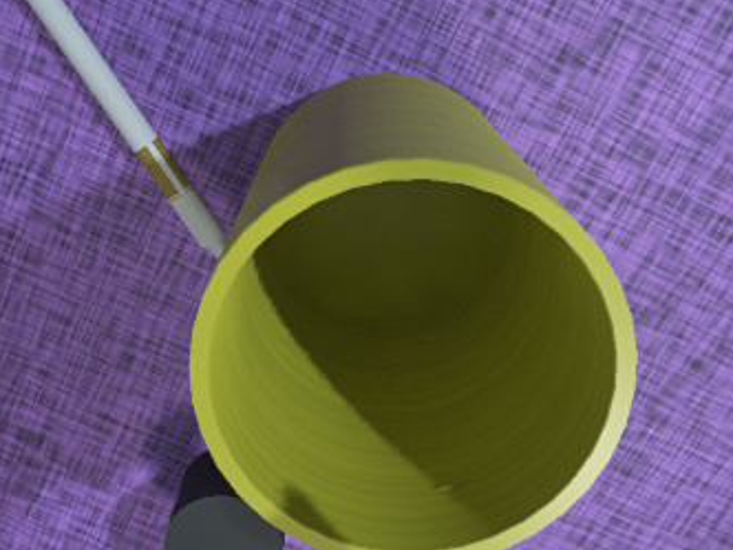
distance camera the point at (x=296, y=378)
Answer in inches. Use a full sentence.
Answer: The camera sees the point at (x=296, y=378) at a depth of 8.2 inches.
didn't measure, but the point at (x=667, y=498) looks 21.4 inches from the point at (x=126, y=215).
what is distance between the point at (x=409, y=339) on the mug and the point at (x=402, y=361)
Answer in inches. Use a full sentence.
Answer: The direct distance between the point at (x=409, y=339) on the mug and the point at (x=402, y=361) works out to 0.5 inches.
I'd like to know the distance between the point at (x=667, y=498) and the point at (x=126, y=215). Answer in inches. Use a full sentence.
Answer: A string stretched from the point at (x=667, y=498) to the point at (x=126, y=215) would measure 7.1 inches.
